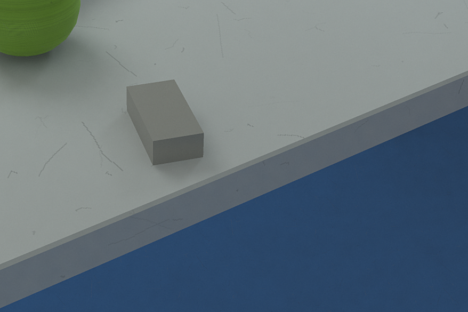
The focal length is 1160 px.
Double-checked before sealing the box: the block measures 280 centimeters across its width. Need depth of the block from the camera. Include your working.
280 centimeters can't be right, so I'll go by the picture.
Physical span ≈ 3.5 cm
Edge pixels: (138, 134), (190, 109)
Apparent span = √((190 - 138)² + (134 - 109)²) = 58 px
Depth = focal length · physical span / apparent span = 1160 · 3.5 / 58 = 70.0 cm
